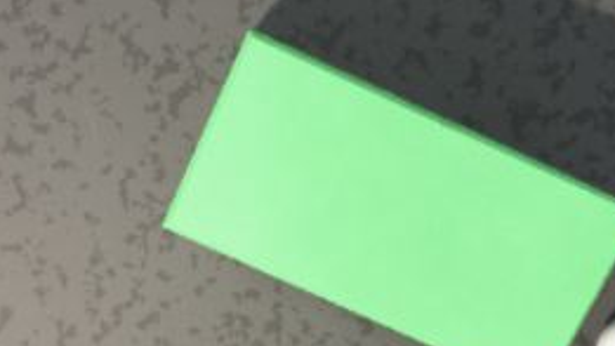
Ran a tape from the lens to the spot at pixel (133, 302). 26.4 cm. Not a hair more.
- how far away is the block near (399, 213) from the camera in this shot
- approx. 20.6 cm
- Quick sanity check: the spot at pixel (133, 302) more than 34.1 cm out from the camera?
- no
